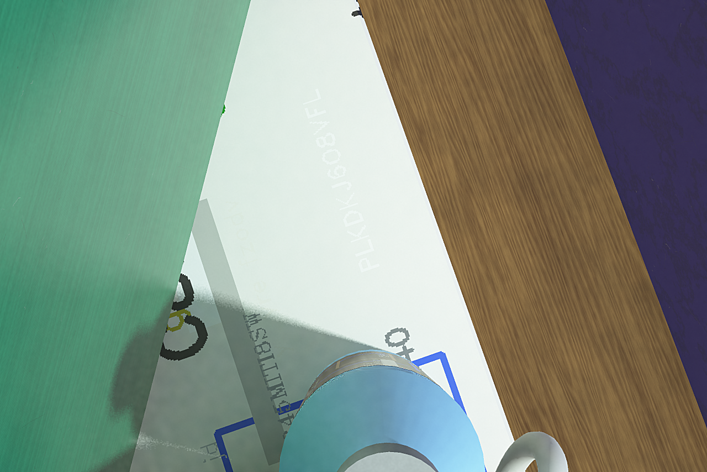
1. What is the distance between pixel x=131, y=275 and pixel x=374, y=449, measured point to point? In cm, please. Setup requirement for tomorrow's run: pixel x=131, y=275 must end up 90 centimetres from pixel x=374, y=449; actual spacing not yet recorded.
approx. 12.3 centimetres
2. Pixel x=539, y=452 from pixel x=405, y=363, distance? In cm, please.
approx. 5.5 centimetres
